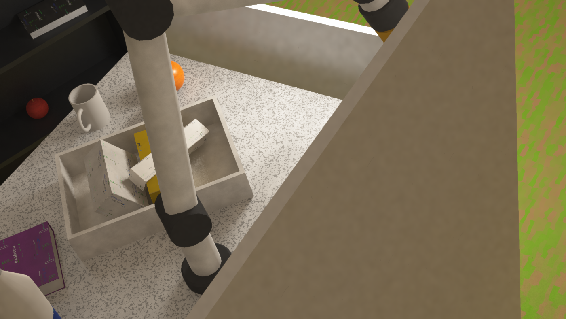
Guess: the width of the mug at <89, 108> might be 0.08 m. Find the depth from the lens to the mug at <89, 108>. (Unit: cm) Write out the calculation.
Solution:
Physical size ≈ 7.1 cm
Opposite edges: (76, 114), (103, 100)
Apparent size = √((103 - 76)² + (114 - 100)²) = 30 px
Focal length ≈ 850 px
Depth = focal length × physical size / apparent size = 850 × 7.1 / 30 = 201.2 cm
